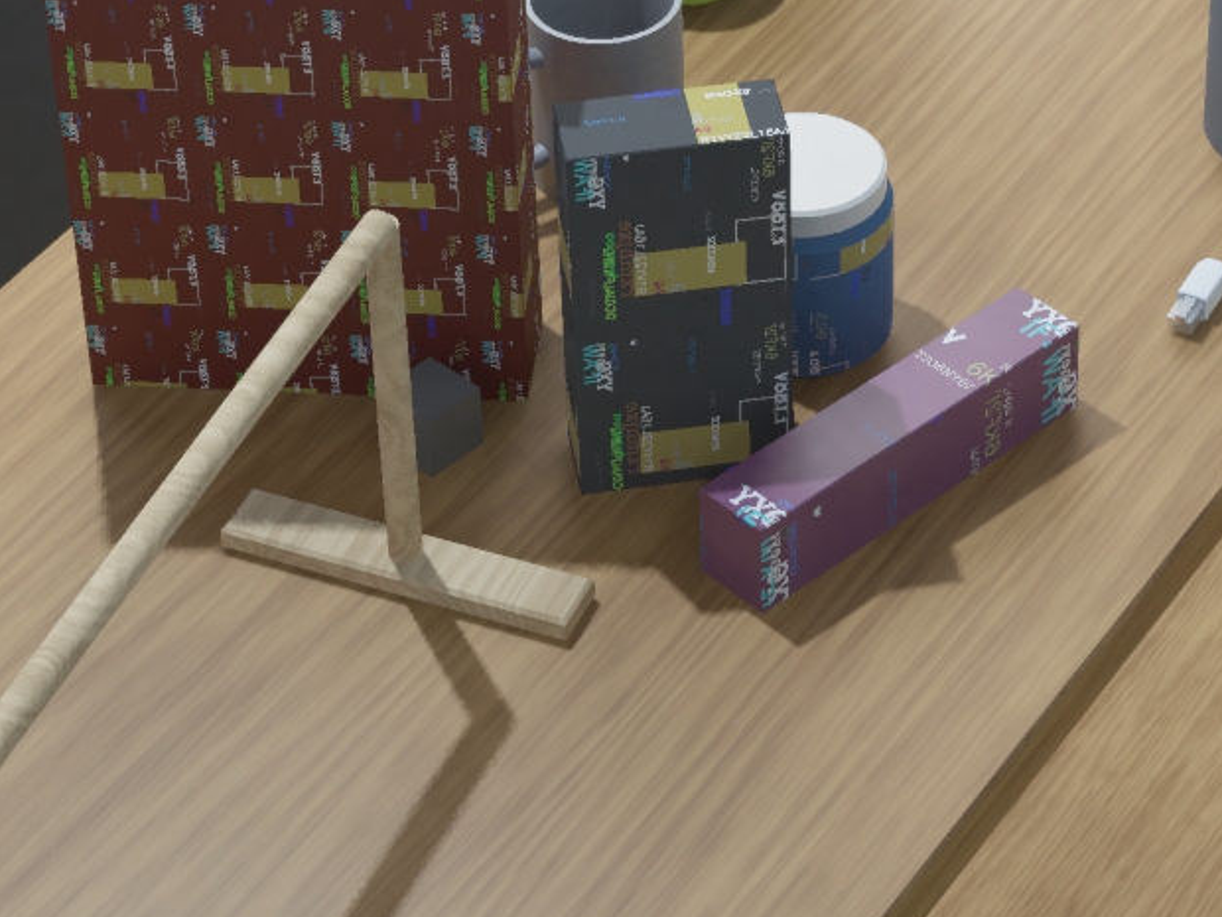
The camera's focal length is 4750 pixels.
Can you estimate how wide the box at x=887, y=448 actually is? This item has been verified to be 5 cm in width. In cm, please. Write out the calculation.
Real size = 5.0 cm (as stated)
No estimate is needed, so the answer is 5.0 cm.
